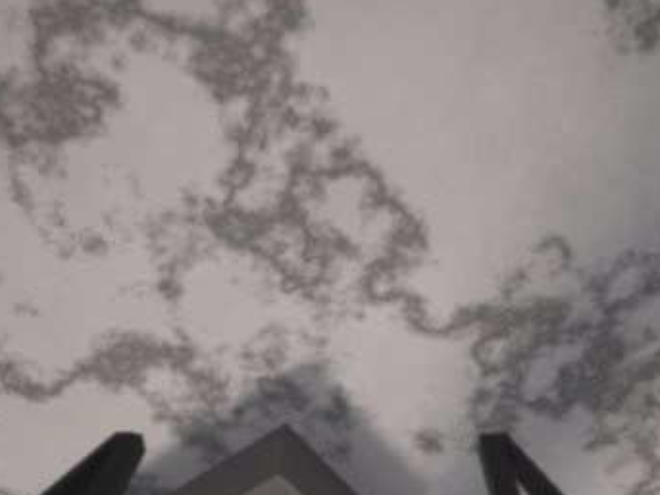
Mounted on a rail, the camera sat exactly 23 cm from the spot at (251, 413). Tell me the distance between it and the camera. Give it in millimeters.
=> 230 millimetres
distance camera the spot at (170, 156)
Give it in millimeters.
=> 190 millimetres
